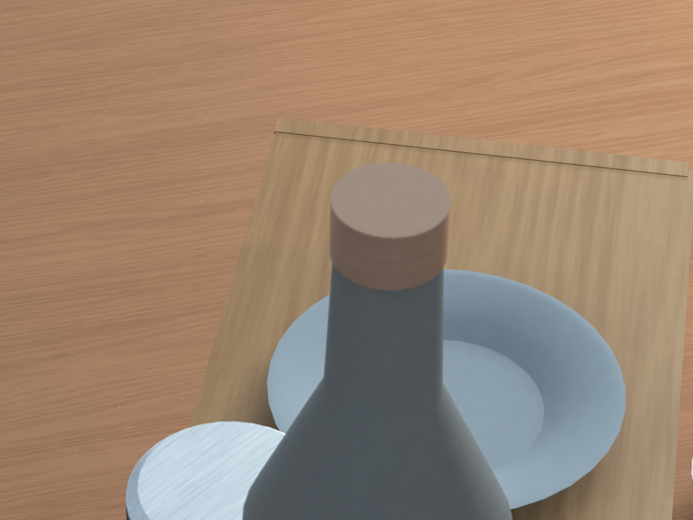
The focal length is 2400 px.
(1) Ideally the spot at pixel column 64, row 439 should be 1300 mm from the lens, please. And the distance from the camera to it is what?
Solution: 1668 mm
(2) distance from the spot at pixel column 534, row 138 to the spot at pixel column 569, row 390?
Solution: 985 mm
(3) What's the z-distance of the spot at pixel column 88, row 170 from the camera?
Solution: 1899 mm
